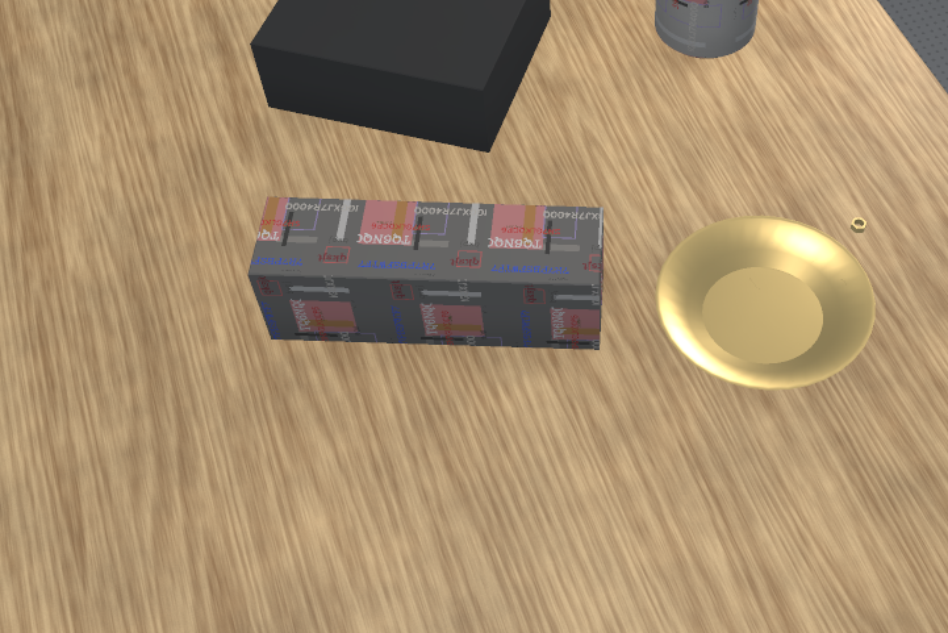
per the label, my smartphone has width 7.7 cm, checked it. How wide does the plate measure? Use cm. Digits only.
14.2
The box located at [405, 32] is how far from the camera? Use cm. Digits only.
91.2
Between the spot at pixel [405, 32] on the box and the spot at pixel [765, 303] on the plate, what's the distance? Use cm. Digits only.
32.2
